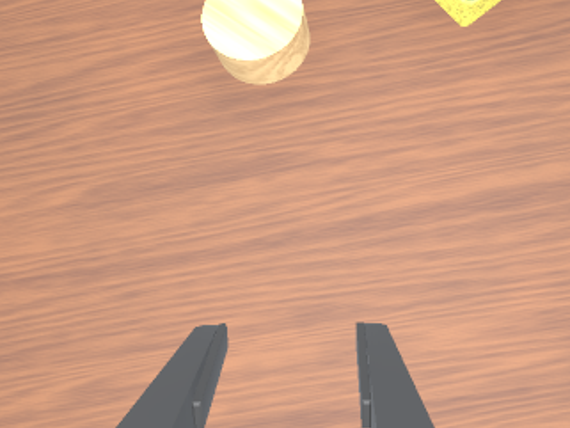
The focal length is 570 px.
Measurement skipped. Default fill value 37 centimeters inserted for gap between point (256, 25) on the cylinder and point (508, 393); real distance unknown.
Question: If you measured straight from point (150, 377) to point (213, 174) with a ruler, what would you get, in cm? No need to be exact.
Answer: 8 centimeters

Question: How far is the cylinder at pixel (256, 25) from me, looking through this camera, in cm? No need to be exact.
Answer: 22 centimeters

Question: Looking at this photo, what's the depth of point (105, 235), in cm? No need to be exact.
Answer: 24 centimeters

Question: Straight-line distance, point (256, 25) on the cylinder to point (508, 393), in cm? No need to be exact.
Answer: 17 centimeters

